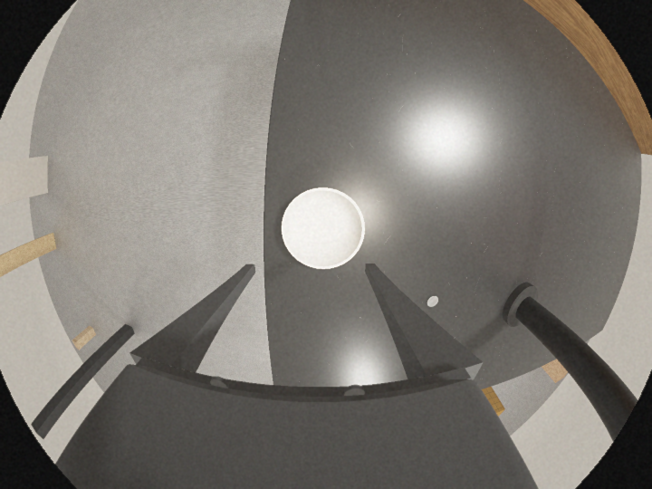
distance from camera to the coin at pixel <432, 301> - 28.6 centimeters
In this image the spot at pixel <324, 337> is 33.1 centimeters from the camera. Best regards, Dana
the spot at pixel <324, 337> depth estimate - 33.1 centimeters
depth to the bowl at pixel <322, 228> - 27.4 centimeters
